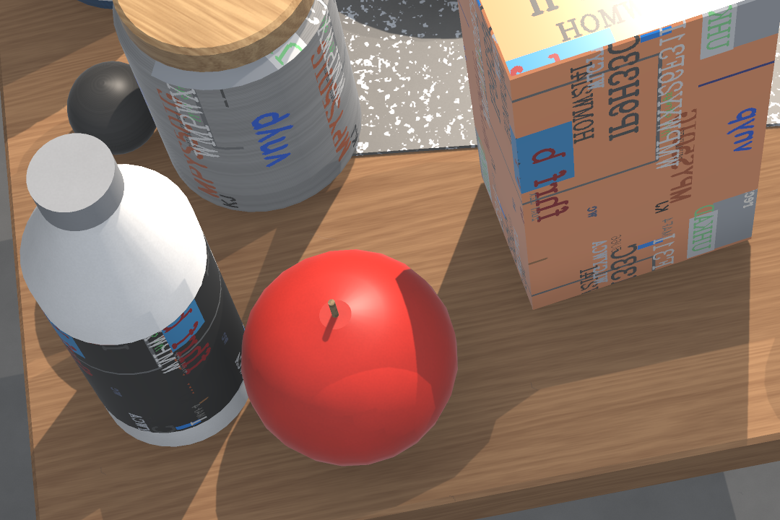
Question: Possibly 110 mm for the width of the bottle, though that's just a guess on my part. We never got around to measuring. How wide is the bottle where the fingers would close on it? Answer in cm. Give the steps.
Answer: Depth ~ 65.7 cm
Opposite edges: (58, 334), (205, 241)
Apparent span = sqrt((205 - 58)**2 + (334 - 241)**2) = 174 px
Focal length ~ 1850 px
True span = depth * apparent span / focal length = 65.7 * 174 / 1850 = 6.2 cm
